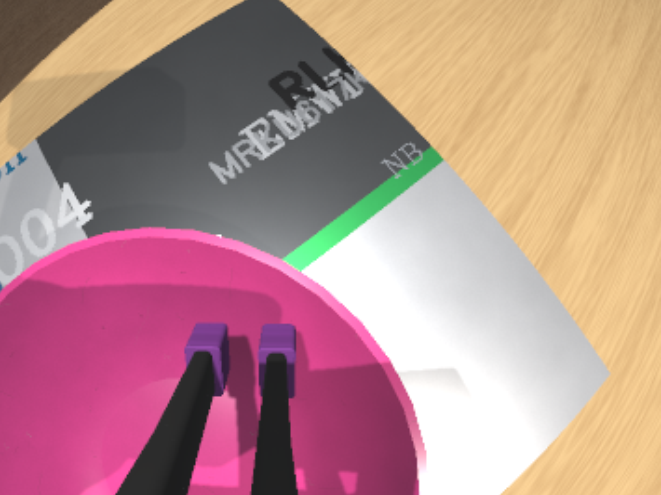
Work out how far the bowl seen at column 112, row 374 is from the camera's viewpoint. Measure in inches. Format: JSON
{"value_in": 6.2}

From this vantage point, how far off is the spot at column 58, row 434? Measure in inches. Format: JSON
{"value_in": 5.7}

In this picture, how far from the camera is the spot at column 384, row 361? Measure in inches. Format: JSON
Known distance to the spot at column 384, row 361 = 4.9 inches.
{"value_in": 4.9}

